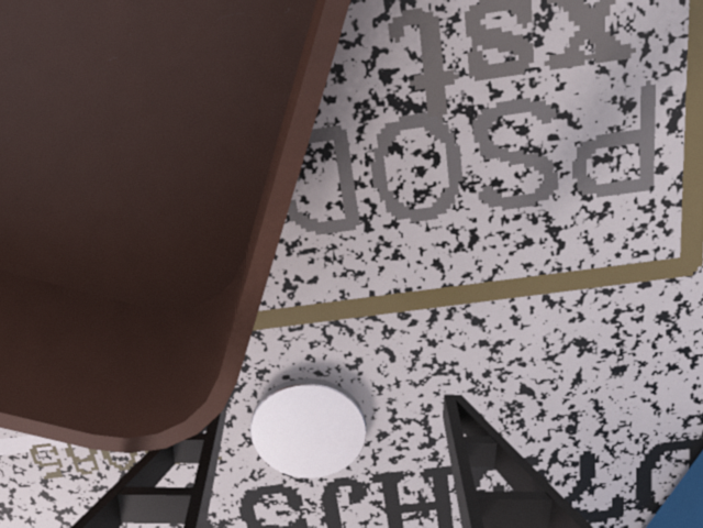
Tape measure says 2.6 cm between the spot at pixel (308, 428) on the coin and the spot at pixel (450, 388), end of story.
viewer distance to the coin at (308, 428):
15 cm
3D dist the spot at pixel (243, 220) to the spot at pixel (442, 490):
6.5 cm
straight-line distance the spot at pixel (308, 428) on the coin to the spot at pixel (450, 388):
2.6 cm
